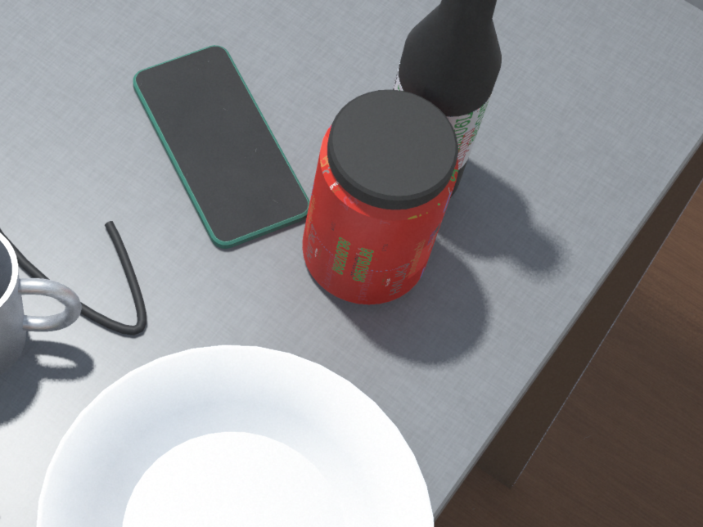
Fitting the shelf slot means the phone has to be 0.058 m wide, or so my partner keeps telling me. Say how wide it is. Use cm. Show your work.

Depth ≈ 110.4 cm
Endpoints: (174, 169), (266, 122)
Apparent size = sqrt((266 - 174)^2 + (169 - 122)^2) = 103 px
Focal length ≈ 1630 px
Real size = depth * apparent size / focal length = 110.4 * 103 / 1630 = 7.0 cm
